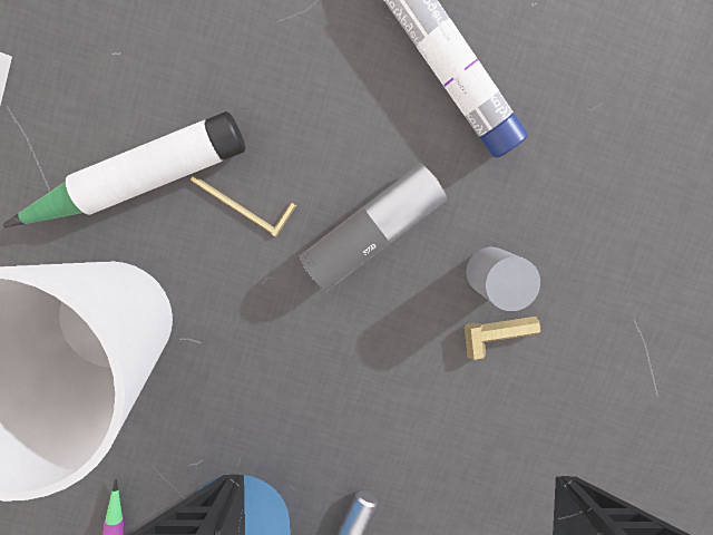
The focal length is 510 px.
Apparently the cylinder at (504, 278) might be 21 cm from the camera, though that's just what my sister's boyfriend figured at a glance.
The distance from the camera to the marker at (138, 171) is 21.9 cm.
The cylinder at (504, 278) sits 21.9 cm from the camera.
